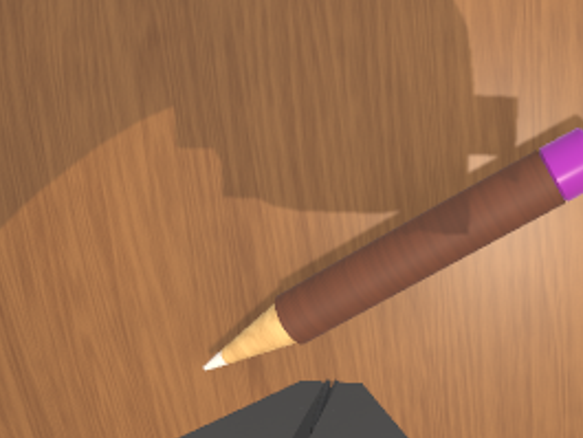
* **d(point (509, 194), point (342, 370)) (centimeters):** 8.9
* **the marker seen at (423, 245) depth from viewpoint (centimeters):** 21.1
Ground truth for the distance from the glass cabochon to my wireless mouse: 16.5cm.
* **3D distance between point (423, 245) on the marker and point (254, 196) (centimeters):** 6
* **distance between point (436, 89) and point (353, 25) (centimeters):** 3.2
